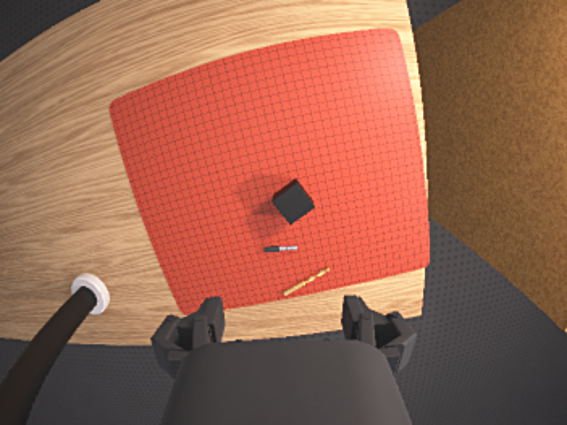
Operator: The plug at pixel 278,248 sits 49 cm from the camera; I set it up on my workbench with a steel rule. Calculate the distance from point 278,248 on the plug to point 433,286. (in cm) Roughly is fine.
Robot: 116 cm
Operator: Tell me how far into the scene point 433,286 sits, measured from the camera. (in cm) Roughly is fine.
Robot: 133 cm
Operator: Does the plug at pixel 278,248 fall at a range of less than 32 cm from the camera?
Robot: No
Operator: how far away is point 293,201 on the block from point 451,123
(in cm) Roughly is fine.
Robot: 68 cm
